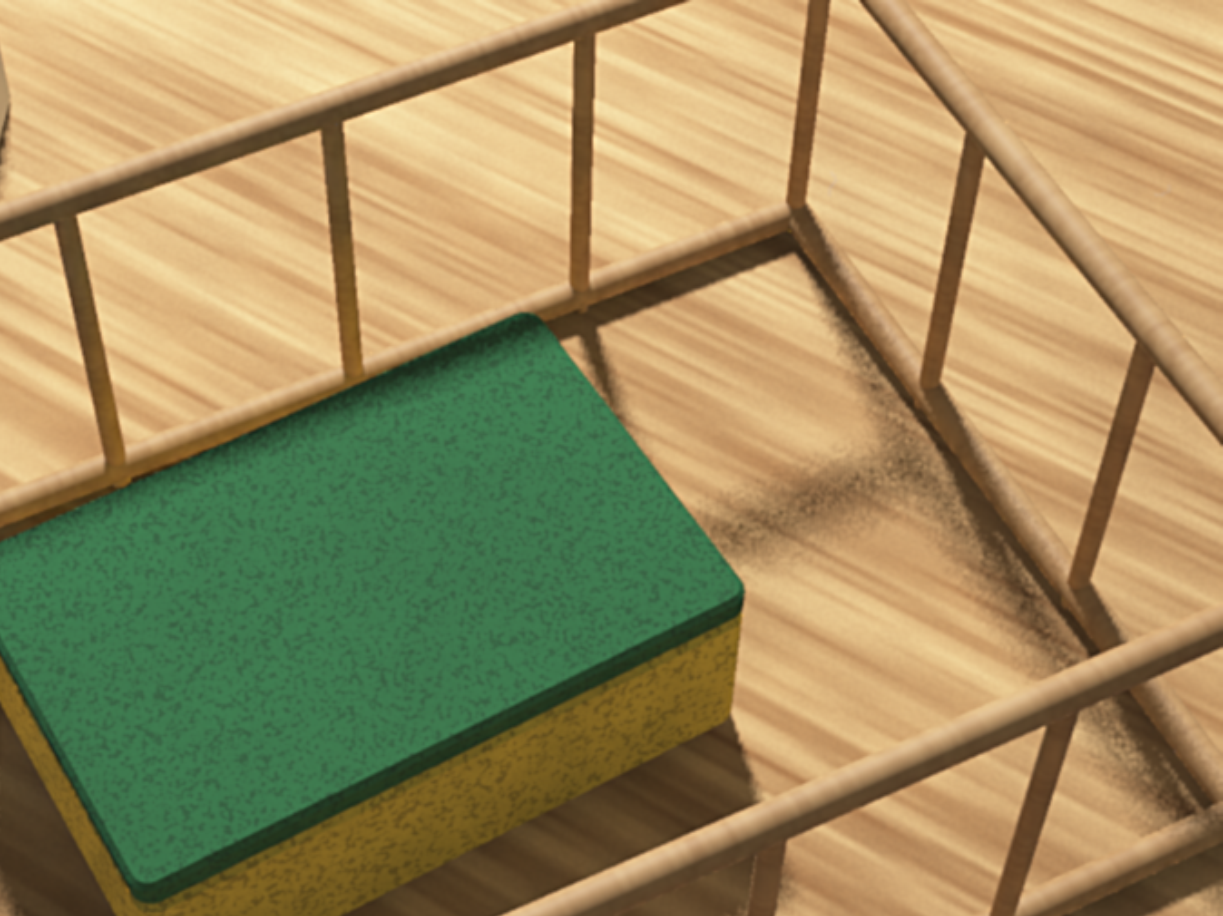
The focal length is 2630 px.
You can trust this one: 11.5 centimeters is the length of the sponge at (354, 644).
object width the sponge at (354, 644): 8 centimeters
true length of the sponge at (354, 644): 11.5 centimeters
